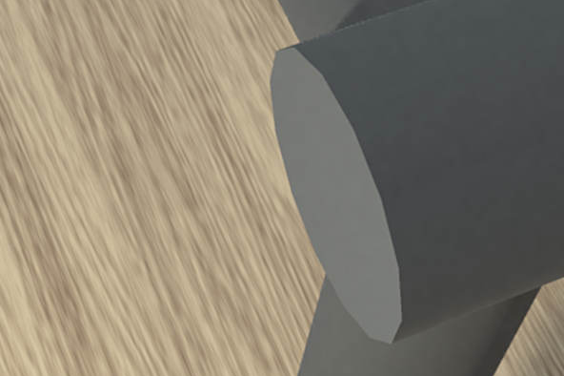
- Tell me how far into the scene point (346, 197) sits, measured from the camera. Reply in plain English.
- Roughly 60.4 centimetres.
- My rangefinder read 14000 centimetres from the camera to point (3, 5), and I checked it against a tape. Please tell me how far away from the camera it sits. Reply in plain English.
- That 14000 centimetres doesn't fit this picture. I'd estimate 144.5 centimetres.
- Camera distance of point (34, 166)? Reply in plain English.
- Maybe 136.2 centimetres.
